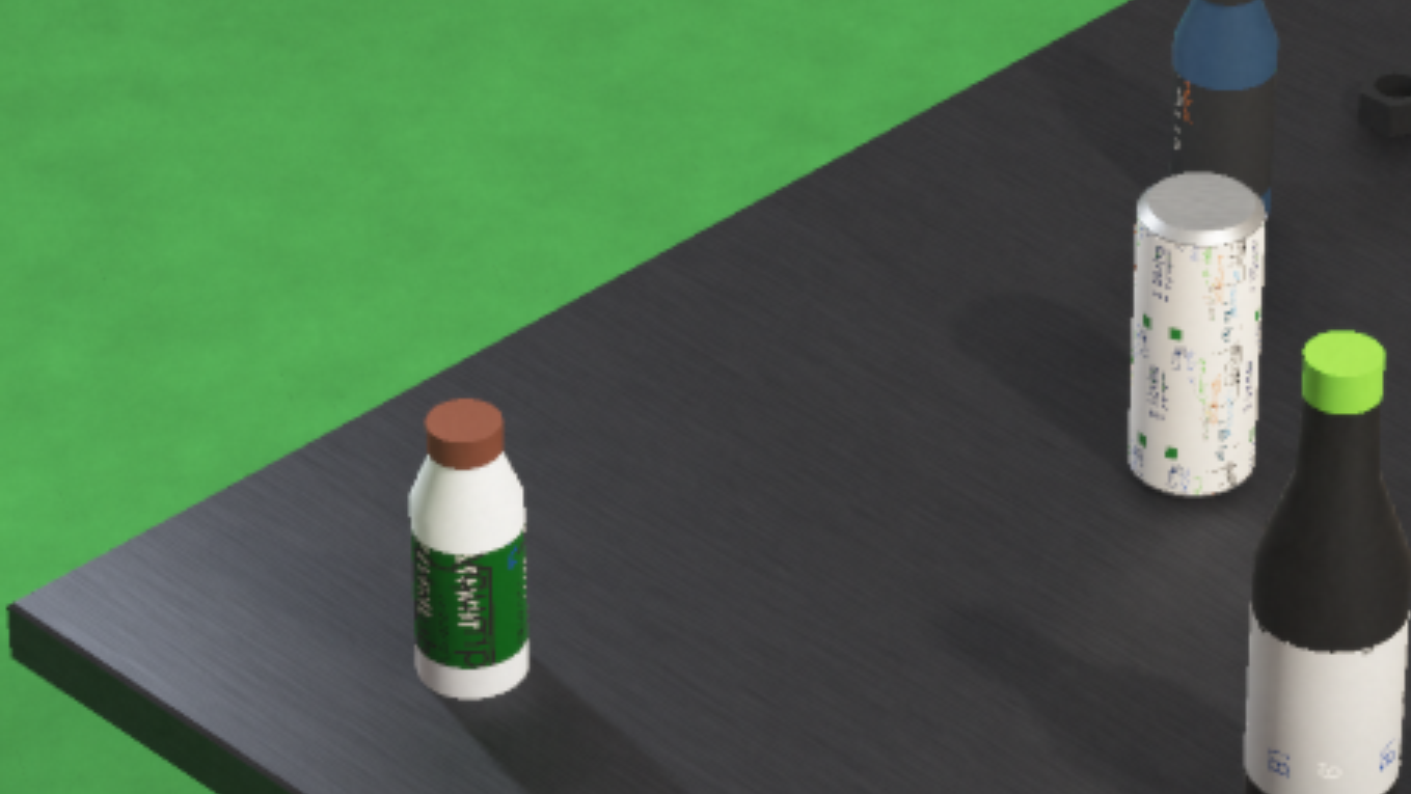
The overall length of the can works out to 14 cm.
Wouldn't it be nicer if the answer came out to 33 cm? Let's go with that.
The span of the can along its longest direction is 14 cm.
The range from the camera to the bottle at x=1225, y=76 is 280 cm.
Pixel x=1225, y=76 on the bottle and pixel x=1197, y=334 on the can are 21 cm apart.
